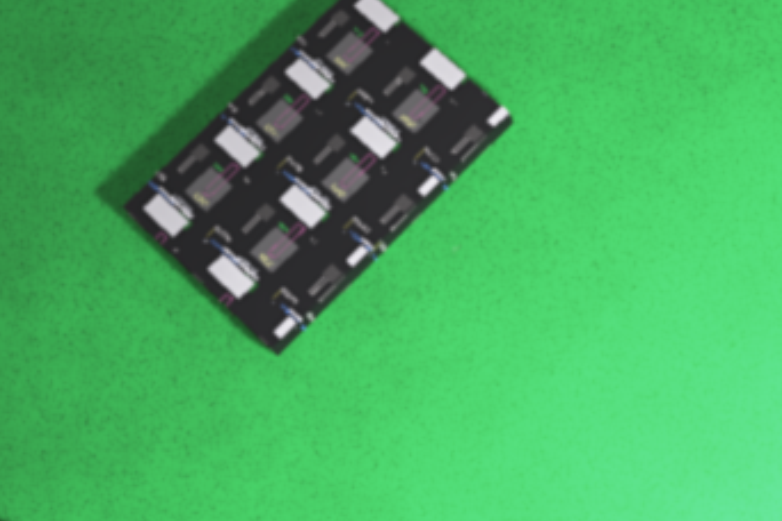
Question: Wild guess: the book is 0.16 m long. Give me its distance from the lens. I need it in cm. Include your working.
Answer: Physical size ≈ 20.1 cm
Edges: (200, 281), (433, 49)
Size in pixels = √((433 - 200)² + (281 - 49)²) = 329 px
Focal length ≈ 2590 px
Depth = focal length · physical size / size in pixels = 2590 · 20.1 / 329 = 158.2 cm
